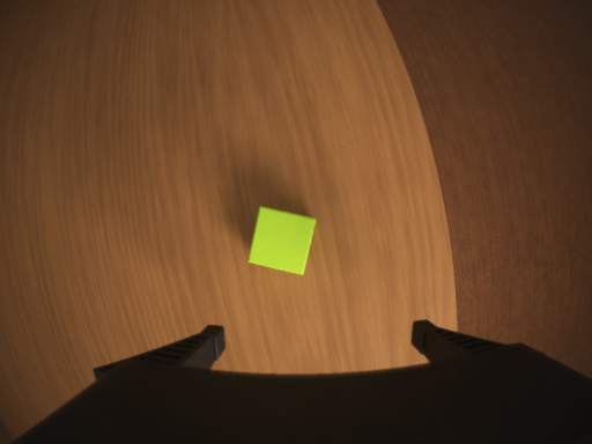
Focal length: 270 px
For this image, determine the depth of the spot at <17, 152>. 201mm.
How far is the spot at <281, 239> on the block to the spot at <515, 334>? 1214mm.
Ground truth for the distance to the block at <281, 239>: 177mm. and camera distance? 177mm.
